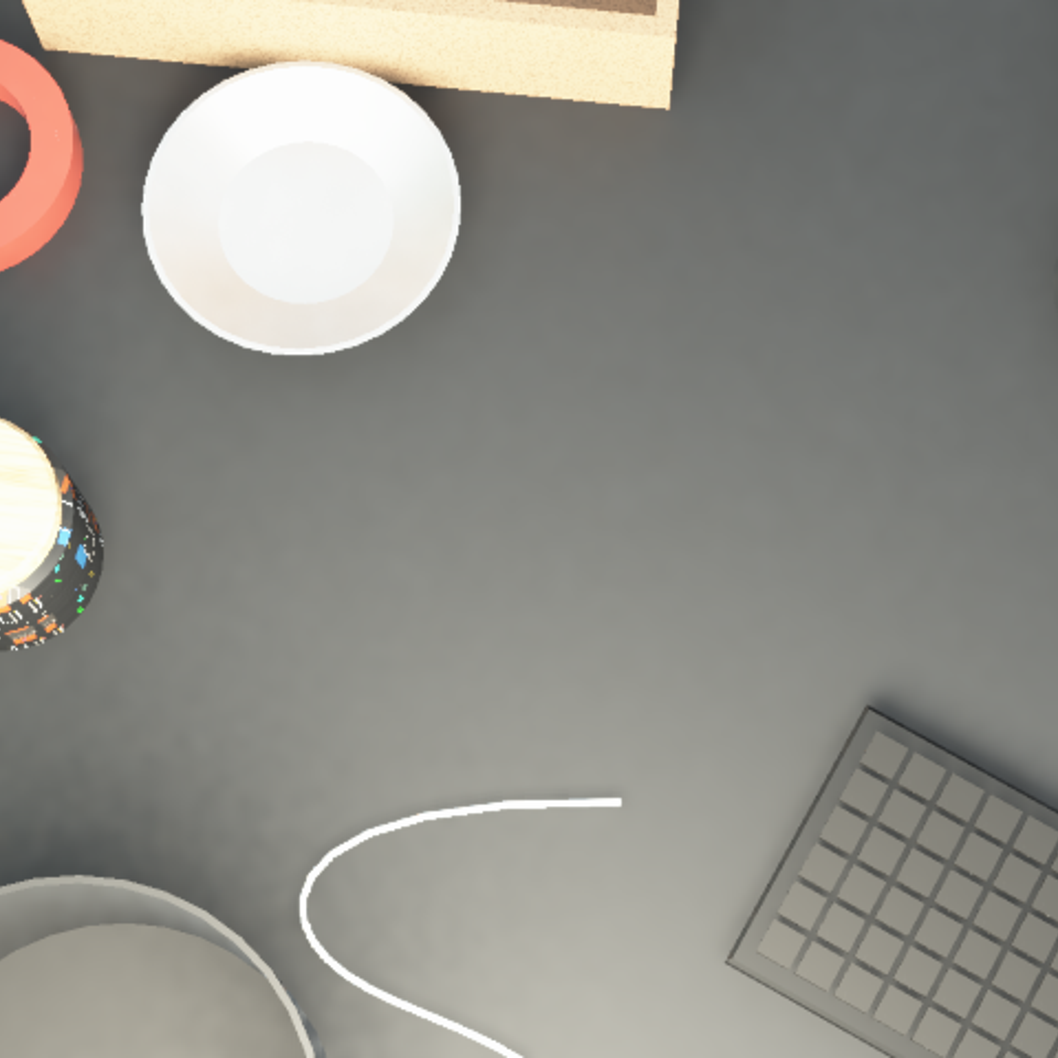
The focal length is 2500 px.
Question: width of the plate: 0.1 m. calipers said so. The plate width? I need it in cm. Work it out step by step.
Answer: True size = 10.0 cm (your figure)
No estimate is needed, so the answer is 10.0 cm.
